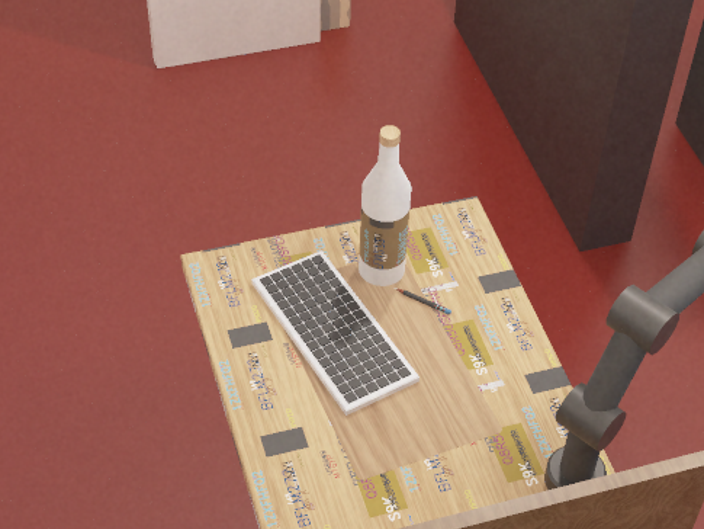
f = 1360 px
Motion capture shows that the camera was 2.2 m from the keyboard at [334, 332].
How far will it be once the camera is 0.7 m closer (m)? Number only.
1.5
